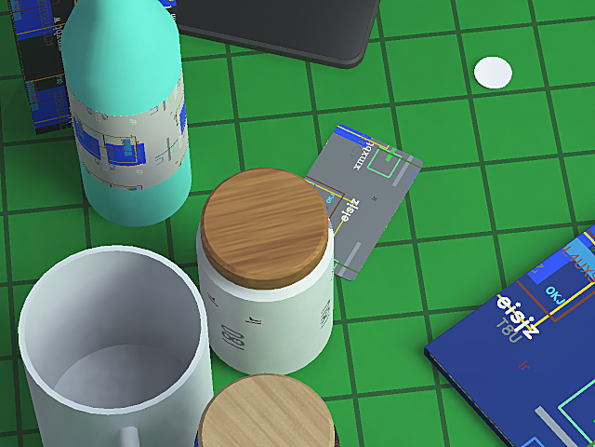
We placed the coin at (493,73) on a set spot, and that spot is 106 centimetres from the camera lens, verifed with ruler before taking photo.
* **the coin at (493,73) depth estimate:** 106 centimetres
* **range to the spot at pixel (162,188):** 100 centimetres
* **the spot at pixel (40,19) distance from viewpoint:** 97 centimetres
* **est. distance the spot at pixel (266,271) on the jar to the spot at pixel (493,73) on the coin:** 19 centimetres
